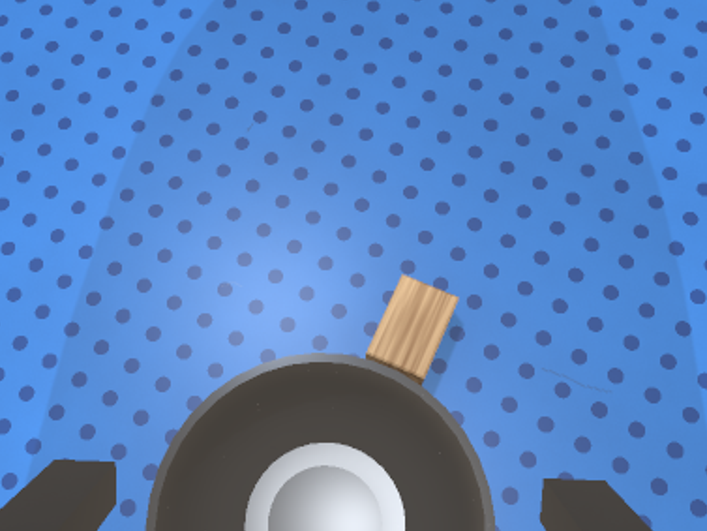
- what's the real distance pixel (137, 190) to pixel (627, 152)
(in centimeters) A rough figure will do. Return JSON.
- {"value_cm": 20}
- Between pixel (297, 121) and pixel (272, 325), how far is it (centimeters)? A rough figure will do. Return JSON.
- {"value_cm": 9}
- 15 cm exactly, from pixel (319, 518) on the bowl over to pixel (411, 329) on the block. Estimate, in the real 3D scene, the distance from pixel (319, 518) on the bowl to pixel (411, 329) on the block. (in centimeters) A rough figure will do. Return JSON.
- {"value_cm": 15}
